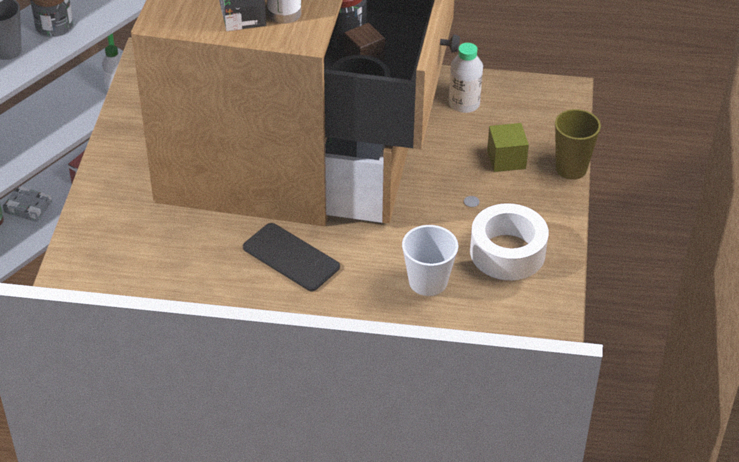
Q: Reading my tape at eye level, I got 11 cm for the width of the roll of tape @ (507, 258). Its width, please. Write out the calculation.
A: Actual size ≈ 11.0 cm, as given
There's nothing to calculate: the width is 11.0 cm.
